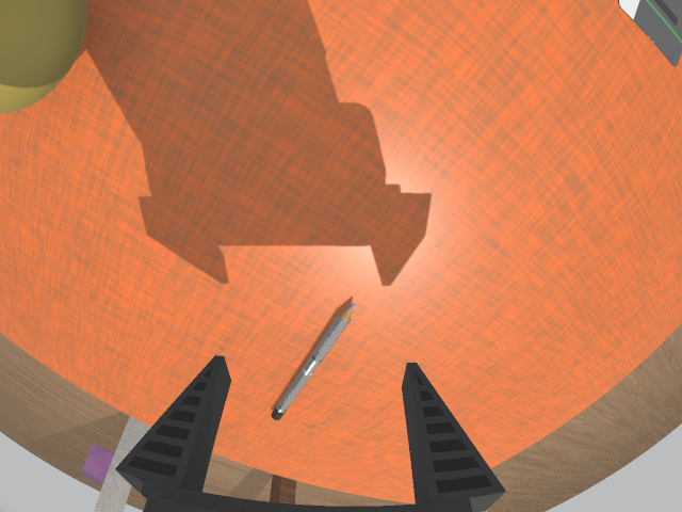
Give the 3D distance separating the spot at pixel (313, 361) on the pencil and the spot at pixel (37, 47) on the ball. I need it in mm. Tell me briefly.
About 196 mm.
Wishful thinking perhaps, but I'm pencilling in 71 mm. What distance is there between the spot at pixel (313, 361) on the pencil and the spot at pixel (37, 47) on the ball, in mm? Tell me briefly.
Looks like 196 mm.
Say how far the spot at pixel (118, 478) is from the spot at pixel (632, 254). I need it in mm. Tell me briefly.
Looks like 1869 mm.
